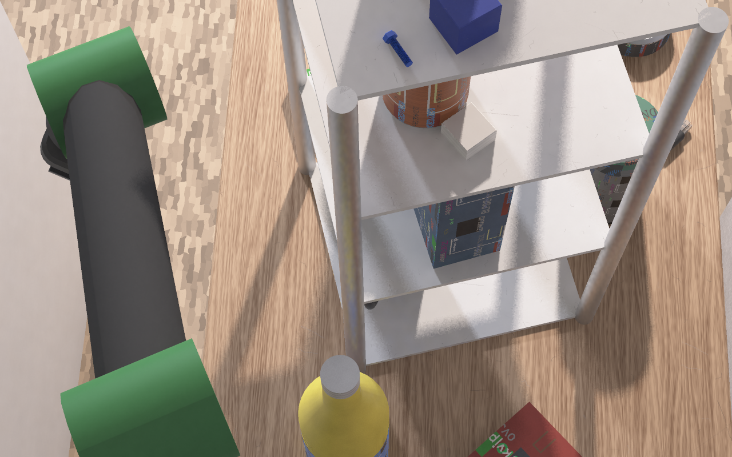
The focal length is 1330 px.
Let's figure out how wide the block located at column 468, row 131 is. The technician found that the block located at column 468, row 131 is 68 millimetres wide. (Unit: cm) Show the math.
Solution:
Real span ≈ 6.8 cm, as given
There's nothing to calculate: the width is 6.8 cm.
